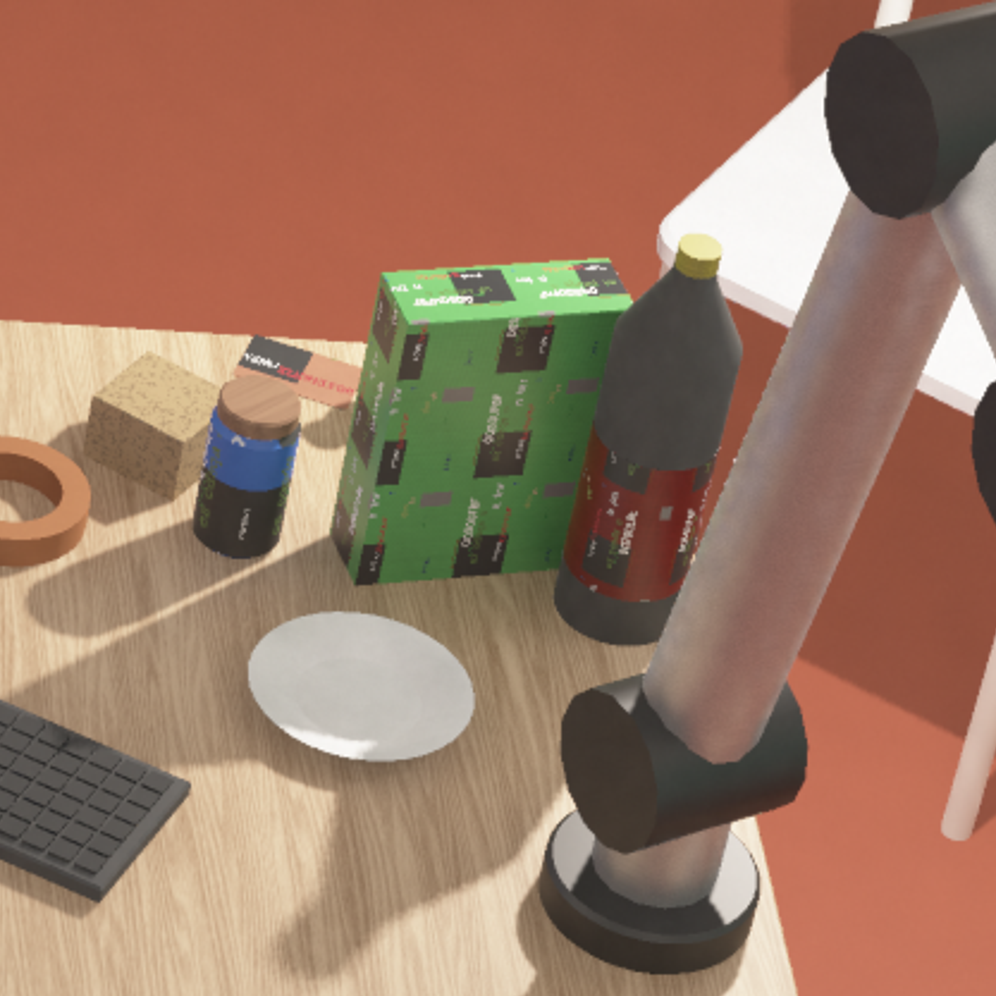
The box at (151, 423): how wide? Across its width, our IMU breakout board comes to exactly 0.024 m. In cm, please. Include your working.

Depth ≈ 440.9 cm
Edges: (97, 392), (205, 449)
Size in pixels = √((205 − 97)² + (449 − 392)²) = 122 px
Focal length ≈ 6380 px
Actual size = depth × size in pixels ÷ focal length = 440.9 × 122 ÷ 6380 = 8.4 cm
